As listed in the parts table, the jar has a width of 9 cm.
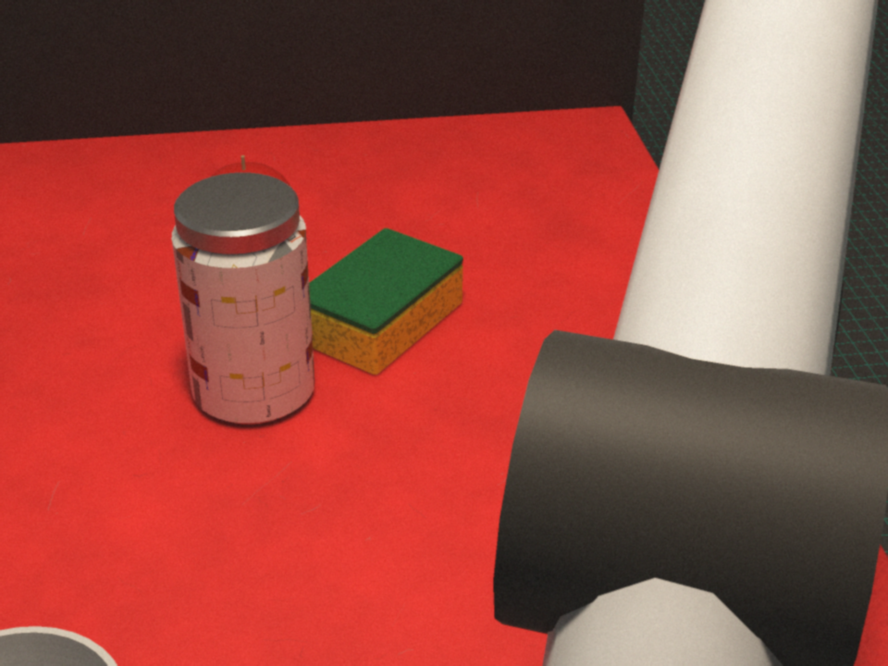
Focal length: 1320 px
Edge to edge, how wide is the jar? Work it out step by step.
True size ≈ 9.0 cm (as stated)
So the width is 9.0 cm.
